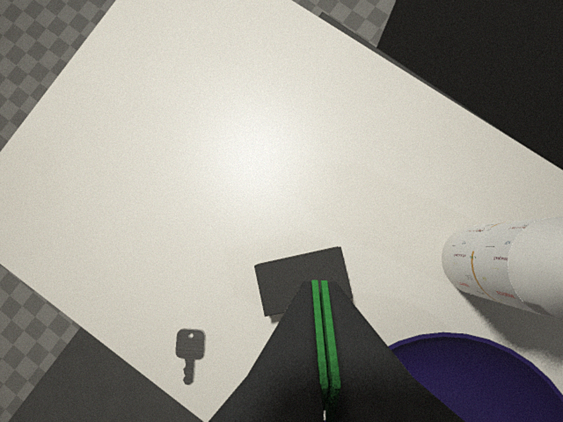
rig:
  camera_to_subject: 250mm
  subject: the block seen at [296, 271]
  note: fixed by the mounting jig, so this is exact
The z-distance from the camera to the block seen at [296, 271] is 250mm.
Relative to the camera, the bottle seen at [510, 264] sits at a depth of 185mm.
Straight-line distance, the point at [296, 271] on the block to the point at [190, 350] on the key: 108mm.
